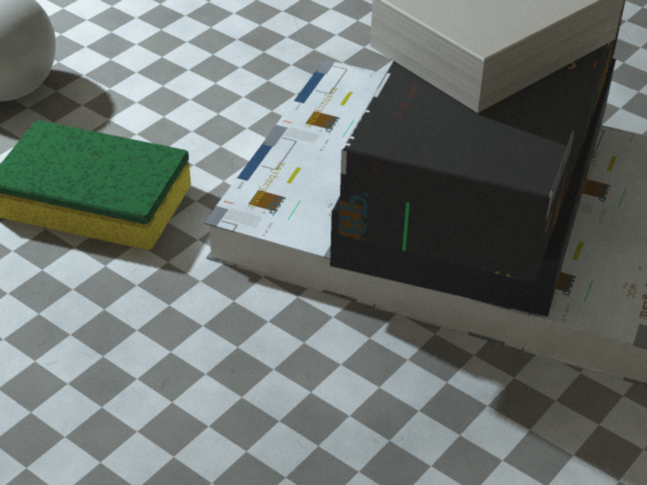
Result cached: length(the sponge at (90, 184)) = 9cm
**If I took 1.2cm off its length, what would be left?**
7.8cm.

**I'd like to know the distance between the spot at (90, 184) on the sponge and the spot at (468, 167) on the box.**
Approx. 20.5cm.

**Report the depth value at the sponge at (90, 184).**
Approx. 59.1cm.

